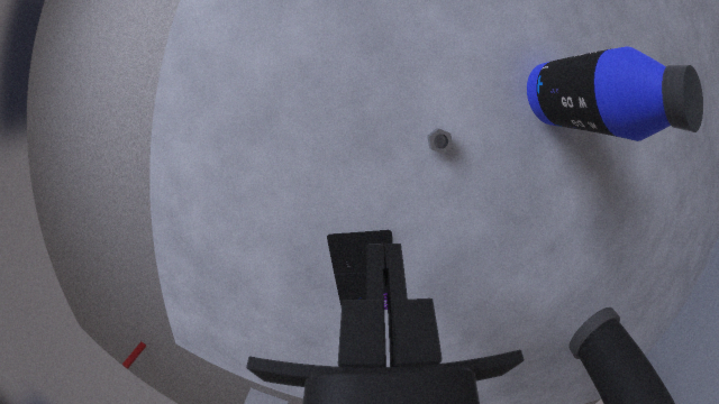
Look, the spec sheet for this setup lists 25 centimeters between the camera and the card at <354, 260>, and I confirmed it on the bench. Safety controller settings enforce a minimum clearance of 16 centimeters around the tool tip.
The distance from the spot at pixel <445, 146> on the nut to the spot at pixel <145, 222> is 213 centimeters.
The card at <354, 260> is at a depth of 25 centimeters.
